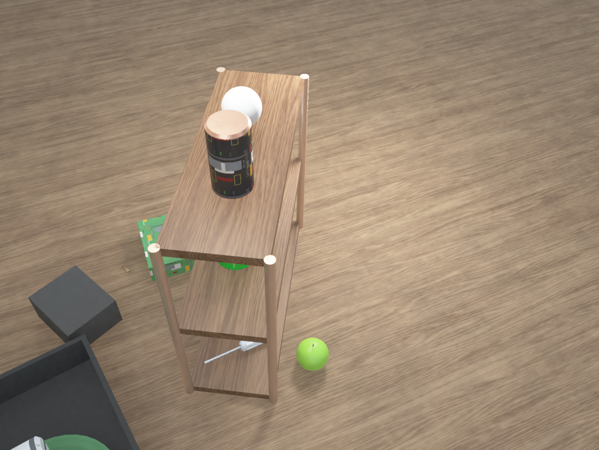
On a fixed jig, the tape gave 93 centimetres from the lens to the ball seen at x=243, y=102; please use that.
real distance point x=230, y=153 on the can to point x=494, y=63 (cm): 144.5
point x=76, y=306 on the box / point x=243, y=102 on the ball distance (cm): 55.5
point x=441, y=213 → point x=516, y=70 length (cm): 76.5
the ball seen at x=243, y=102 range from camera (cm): 93
